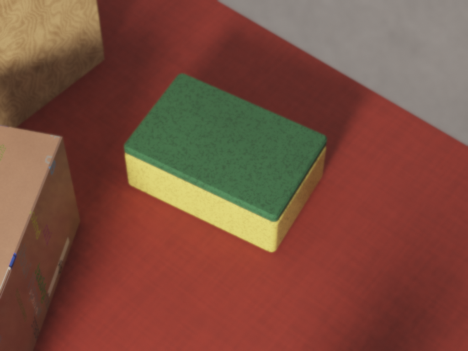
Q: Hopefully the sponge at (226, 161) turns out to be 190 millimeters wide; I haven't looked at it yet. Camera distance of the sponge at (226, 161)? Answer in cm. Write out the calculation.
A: Real size ≈ 6.4 cm
Edge pixels: (196, 215), (250, 103)
Size in pixels = √((250 - 196)² + (215 - 103)²) = 124 px
Focal length ≈ 1060 px
Depth = focal length × real size / size in pixels = 1060 × 6.4 / 124 = 54.7 cm
